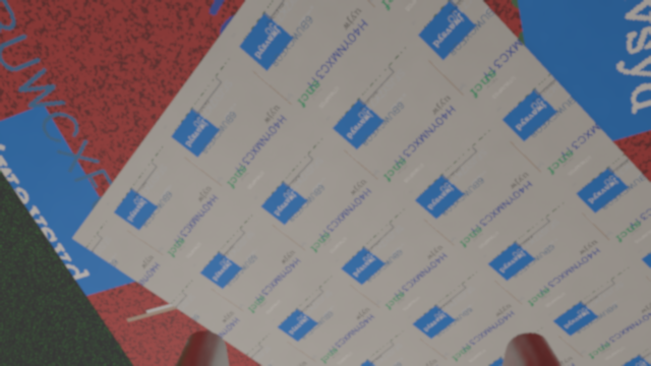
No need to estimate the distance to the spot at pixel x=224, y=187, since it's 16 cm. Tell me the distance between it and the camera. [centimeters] 16 centimetres
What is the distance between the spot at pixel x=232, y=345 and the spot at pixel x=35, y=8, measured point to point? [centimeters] 15.4 centimetres
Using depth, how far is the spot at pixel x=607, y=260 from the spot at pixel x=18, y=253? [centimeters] 112.8 centimetres
